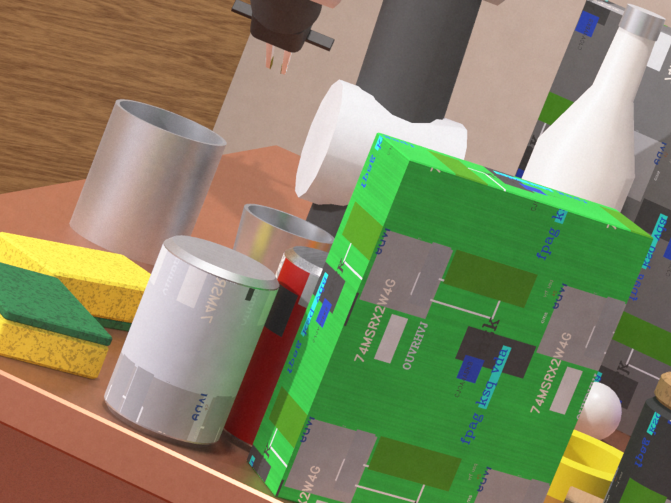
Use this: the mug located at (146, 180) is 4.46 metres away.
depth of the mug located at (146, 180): 4.46 metres
